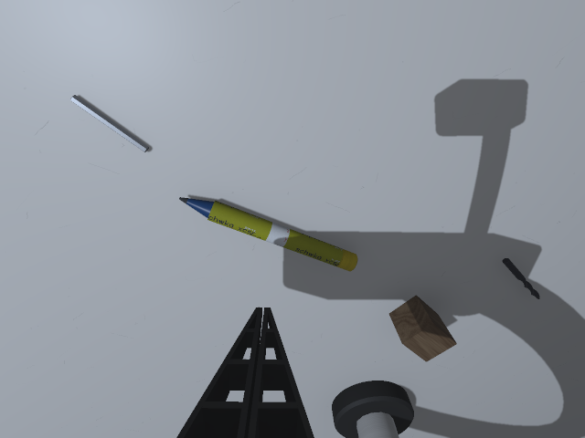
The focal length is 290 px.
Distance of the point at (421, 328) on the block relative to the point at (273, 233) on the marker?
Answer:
~14.6 centimeters.
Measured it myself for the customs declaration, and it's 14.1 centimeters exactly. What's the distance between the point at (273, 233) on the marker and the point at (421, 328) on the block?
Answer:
14.1 centimeters.
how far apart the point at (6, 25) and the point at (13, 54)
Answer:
~1.4 centimeters.
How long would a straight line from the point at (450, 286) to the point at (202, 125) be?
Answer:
~23.5 centimeters.
